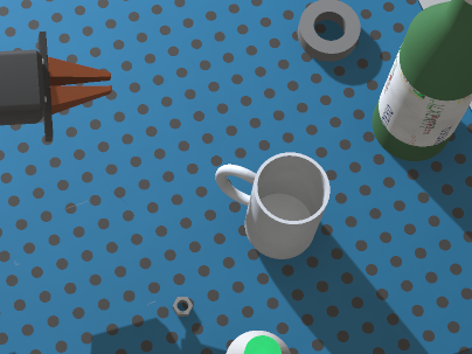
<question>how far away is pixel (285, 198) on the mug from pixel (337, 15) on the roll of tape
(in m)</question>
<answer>0.2 m.</answer>
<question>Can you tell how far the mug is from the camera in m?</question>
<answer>1.31 m.</answer>
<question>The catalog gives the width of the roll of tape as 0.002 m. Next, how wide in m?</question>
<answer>It looks closer to 0.06 m, so I'd double-check that 0.002 m.</answer>
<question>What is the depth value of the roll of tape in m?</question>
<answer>1.37 m.</answer>
